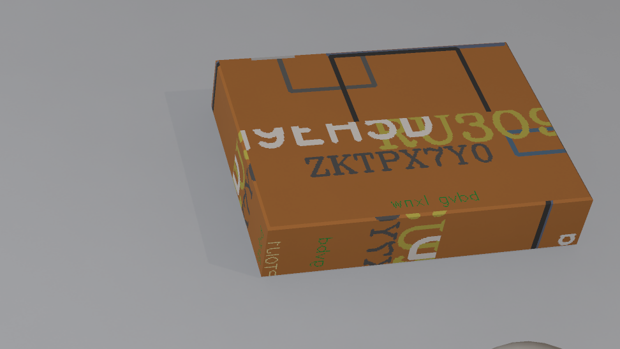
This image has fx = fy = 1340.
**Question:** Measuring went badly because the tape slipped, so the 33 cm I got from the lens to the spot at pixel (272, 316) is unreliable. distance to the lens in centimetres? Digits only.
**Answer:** 41.6

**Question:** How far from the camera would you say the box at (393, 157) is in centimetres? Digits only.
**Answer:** 44.2

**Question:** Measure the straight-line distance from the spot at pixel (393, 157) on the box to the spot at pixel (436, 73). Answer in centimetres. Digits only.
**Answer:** 5

